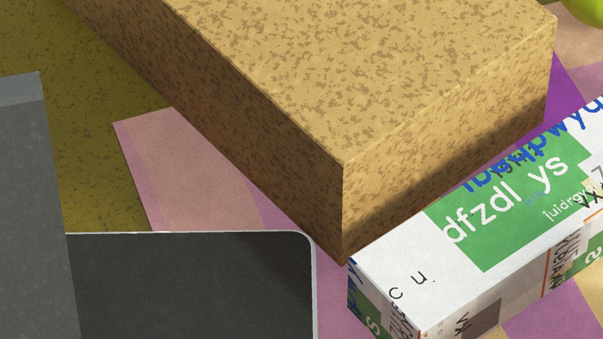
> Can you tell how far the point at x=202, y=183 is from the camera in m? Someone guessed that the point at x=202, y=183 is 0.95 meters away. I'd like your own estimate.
0.97
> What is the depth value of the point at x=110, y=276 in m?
0.93
